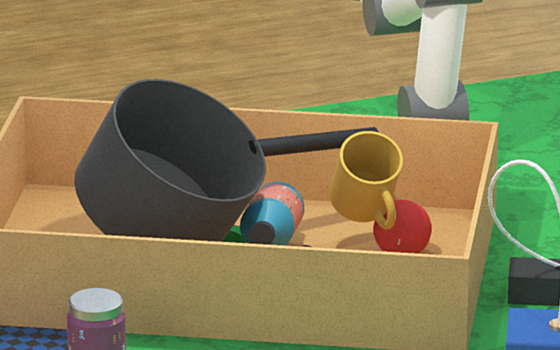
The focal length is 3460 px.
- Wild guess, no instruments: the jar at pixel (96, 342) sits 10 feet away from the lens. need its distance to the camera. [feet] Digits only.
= 13
